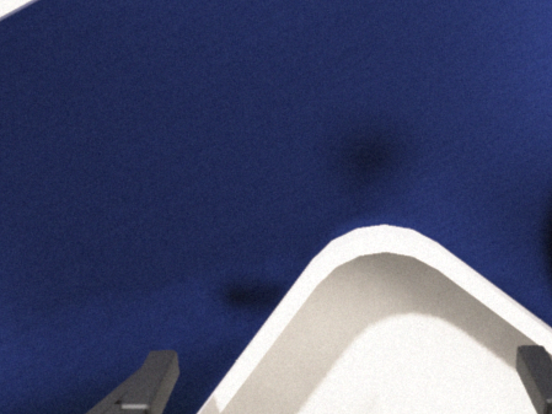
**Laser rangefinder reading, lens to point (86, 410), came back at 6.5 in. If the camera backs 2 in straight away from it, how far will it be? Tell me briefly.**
Going by the figure you gave, it's 8.5 in.

